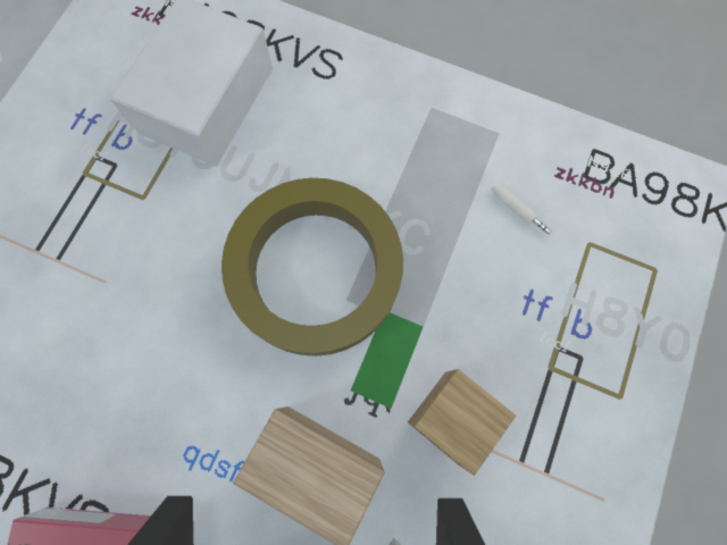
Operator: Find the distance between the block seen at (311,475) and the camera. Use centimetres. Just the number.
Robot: 22.4
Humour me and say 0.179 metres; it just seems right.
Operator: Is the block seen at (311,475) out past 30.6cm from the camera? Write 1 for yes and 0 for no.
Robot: 0
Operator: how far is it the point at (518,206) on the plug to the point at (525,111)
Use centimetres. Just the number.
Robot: 7.6
